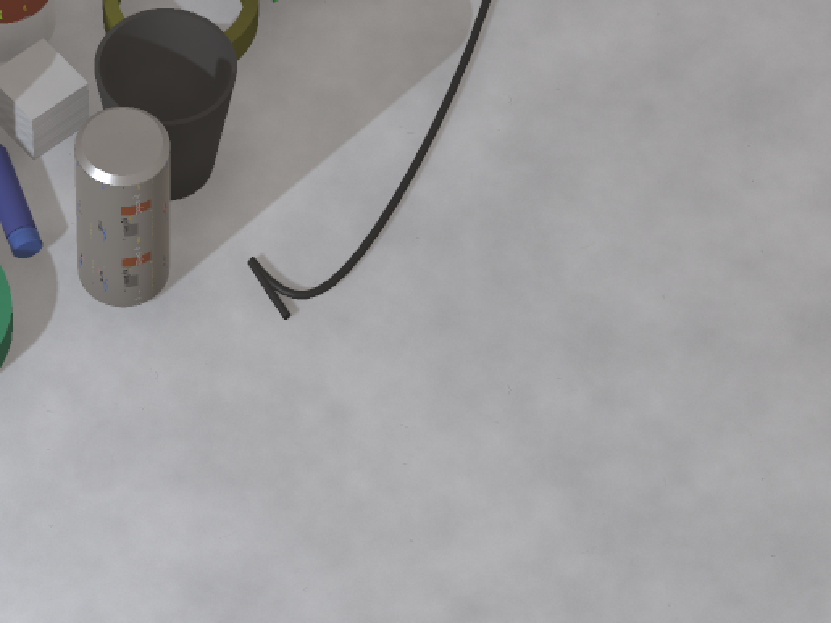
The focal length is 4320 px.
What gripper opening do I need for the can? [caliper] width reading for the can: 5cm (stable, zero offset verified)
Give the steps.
Actual size ≈ 5.0 cm (your figure)
No estimate is needed, so the answer is 5.0 cm.
